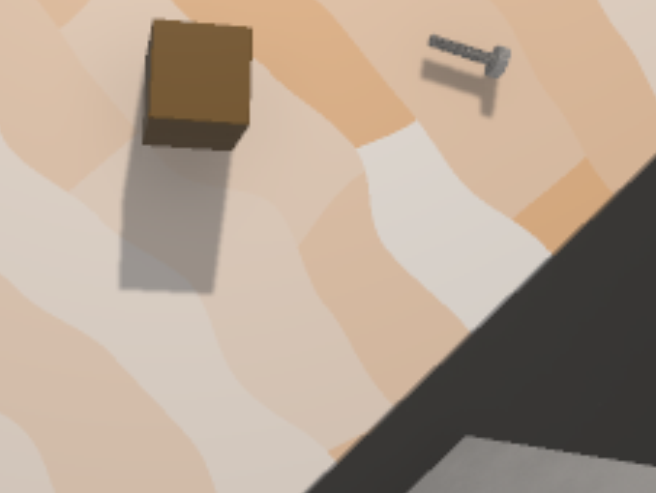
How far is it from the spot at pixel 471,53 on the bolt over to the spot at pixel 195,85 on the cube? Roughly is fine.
approximately 14 centimeters
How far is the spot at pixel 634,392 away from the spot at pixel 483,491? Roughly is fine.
approximately 40 centimeters
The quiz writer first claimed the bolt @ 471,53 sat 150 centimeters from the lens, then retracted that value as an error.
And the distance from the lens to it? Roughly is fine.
approximately 42 centimeters
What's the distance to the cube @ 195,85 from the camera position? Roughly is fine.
approximately 34 centimeters
